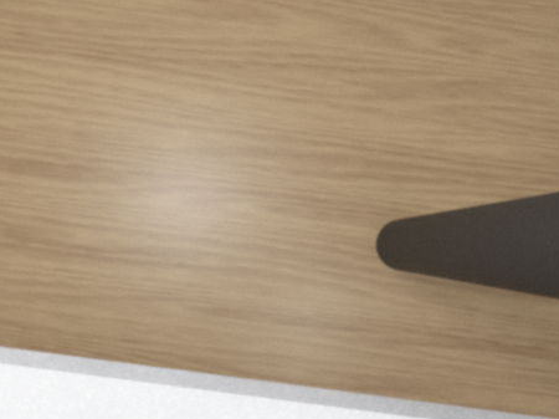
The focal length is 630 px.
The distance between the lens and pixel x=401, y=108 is 111.3 centimetres.
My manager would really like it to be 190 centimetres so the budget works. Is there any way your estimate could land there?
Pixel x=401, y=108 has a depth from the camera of 111.3 centimetres.
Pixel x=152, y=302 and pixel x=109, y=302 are 7.3 centimetres apart.
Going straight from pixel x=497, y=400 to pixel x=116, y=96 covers 84.7 centimetres.
